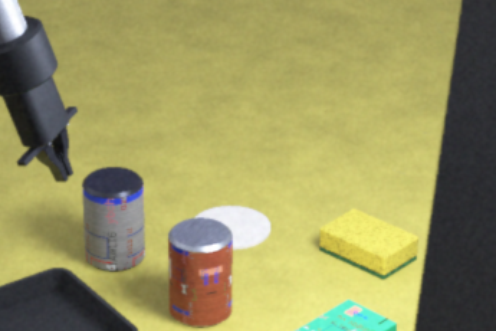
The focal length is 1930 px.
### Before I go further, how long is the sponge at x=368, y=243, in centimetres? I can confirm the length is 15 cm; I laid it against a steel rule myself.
The longest visible dimension of the sponge at x=368, y=243 is 15 cm.

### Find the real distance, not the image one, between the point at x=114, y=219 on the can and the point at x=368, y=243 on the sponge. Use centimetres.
The segment joining the point at x=114, y=219 on the can and the point at x=368, y=243 on the sponge has a length of 41 cm.

